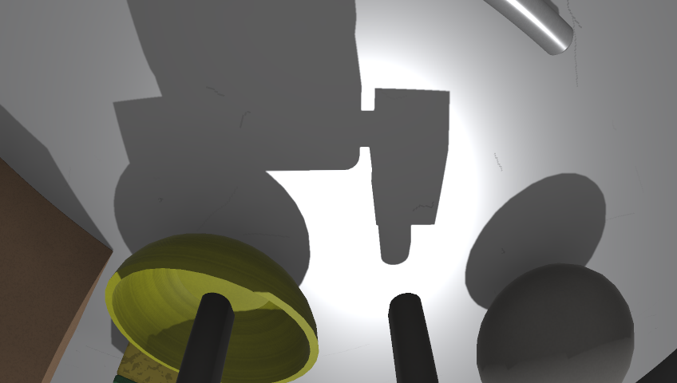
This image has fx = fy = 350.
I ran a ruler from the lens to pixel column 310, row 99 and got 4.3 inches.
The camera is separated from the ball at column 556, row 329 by 4.1 inches.
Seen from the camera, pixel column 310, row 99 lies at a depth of 4.3 inches.
